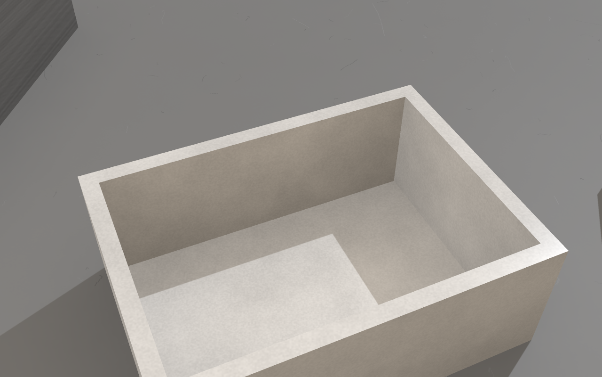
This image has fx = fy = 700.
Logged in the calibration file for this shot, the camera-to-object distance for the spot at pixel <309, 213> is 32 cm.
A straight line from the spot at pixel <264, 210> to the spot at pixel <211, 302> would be 5 cm long.
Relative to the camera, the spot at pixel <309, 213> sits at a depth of 32 cm.
